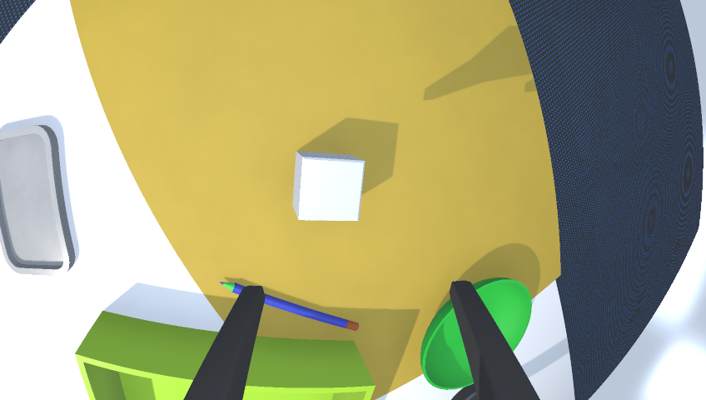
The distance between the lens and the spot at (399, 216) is 26.8 cm.
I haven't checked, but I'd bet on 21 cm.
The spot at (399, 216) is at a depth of 26.8 cm.
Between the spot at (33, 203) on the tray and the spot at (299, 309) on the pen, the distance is 25.5 cm.
